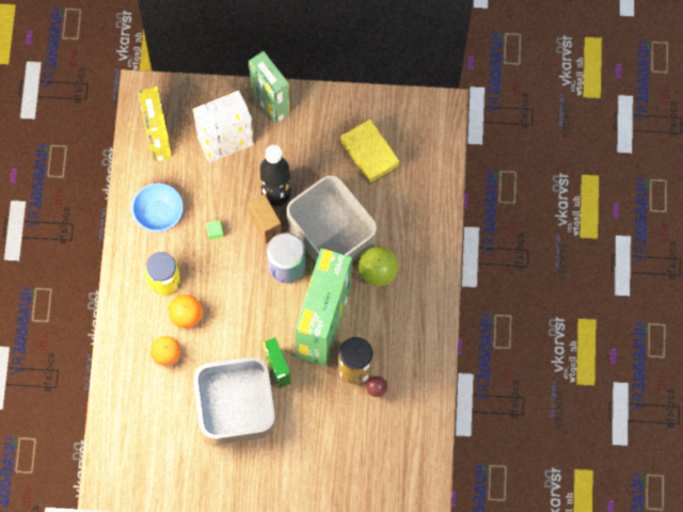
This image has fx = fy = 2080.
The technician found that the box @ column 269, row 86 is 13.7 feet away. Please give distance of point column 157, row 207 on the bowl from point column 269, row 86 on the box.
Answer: Straight line: 1.1 feet.
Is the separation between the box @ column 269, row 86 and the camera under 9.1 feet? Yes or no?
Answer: no
